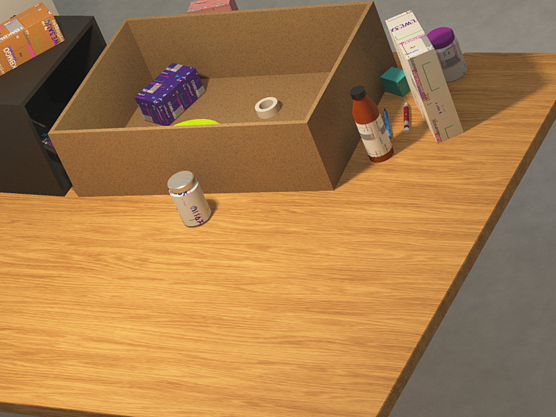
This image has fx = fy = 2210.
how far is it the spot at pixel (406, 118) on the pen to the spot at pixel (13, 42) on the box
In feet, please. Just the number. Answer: 2.8
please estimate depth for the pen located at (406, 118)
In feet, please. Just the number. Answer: 14.6
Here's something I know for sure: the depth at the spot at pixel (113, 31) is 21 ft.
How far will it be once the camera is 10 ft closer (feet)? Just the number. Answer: 11
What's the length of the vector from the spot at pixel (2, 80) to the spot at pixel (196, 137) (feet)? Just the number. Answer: 1.6
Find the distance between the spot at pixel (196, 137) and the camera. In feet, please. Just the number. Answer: 14.4
